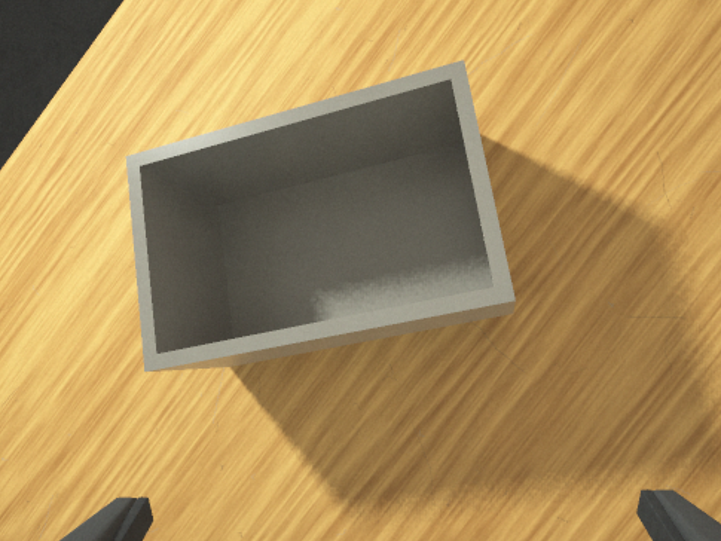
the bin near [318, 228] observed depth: 22.5 centimeters
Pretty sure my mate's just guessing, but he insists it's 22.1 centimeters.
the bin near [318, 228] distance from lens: 22.5 centimeters
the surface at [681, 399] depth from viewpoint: 17.7 centimeters
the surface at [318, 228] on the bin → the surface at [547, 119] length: 10.7 centimeters
